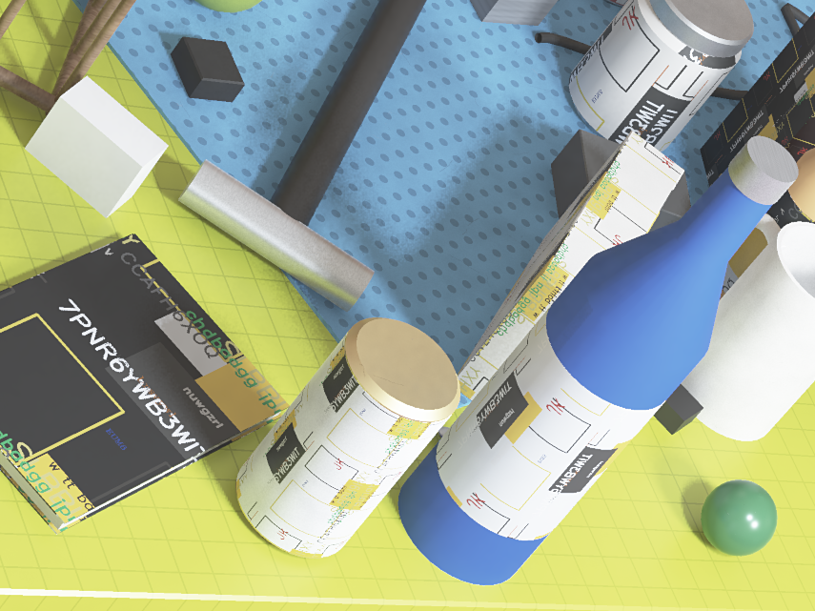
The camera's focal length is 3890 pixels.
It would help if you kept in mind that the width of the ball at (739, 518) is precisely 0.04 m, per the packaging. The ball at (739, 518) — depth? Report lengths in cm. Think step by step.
Real size ≈ 4.0 cm, as given
Opposite edges: (712, 491), (766, 544)
Apparent size = √((766 − 712)² + (544 − 491)²) = 76 px
Depth = focal length × real size / apparent size = 3890 × 4.0 / 76 = 204.7 cm
